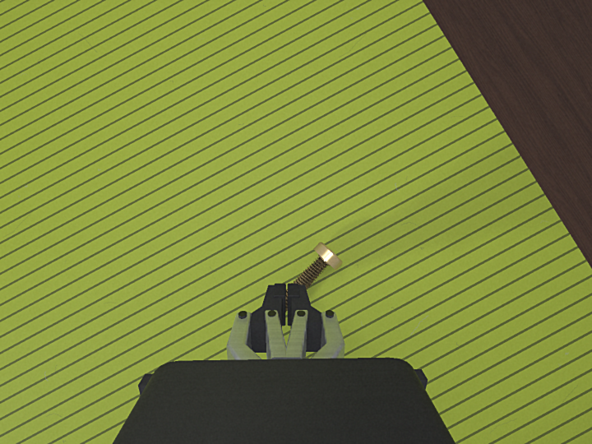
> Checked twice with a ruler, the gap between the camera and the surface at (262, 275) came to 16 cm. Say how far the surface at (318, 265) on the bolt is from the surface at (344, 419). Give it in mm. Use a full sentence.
The segment joining the surface at (318, 265) on the bolt and the surface at (344, 419) has a length of 90 millimeters.
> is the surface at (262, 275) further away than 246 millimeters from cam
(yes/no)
No.
